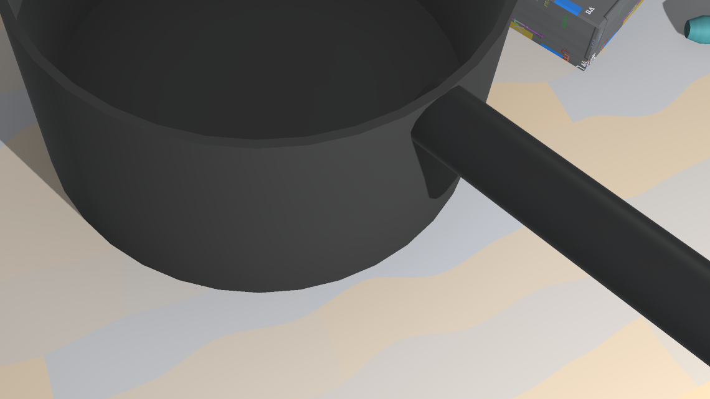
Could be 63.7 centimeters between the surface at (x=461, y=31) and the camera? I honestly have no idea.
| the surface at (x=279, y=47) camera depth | 46.5 centimeters |
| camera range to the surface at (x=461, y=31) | 45.6 centimeters |
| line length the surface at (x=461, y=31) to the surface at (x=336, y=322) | 12.6 centimeters |
